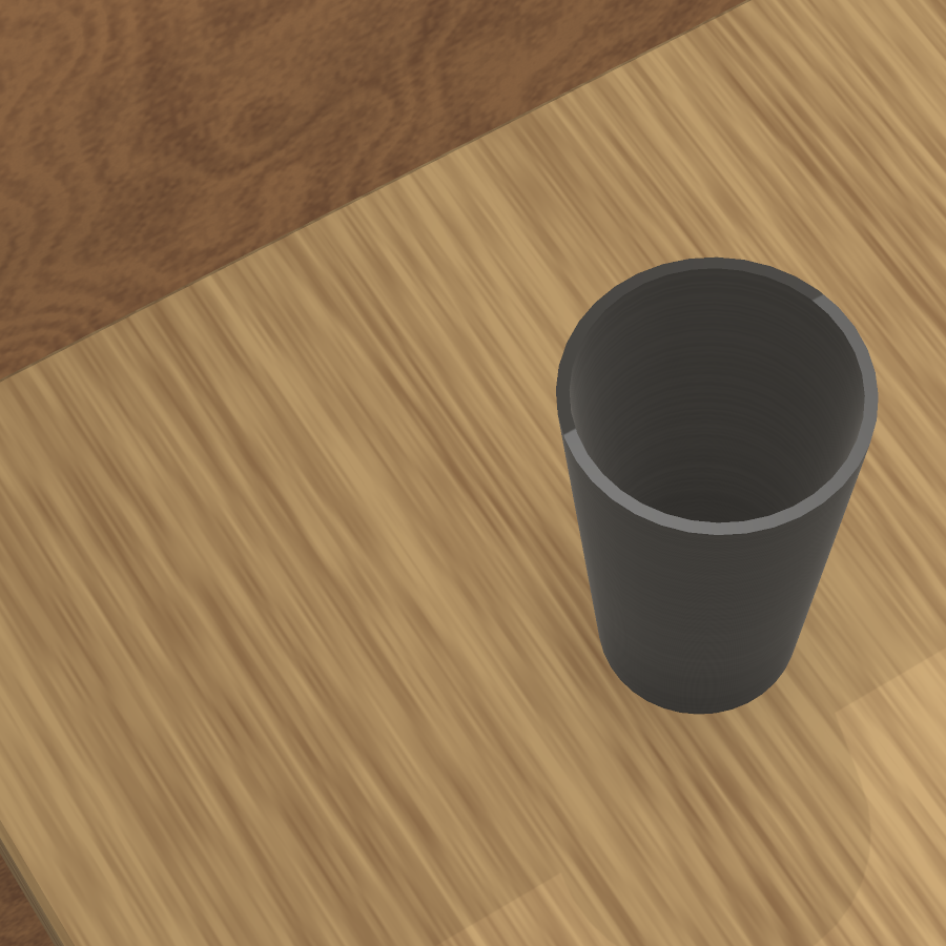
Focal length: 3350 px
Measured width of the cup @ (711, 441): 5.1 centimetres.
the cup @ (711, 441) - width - 5.1 centimetres.
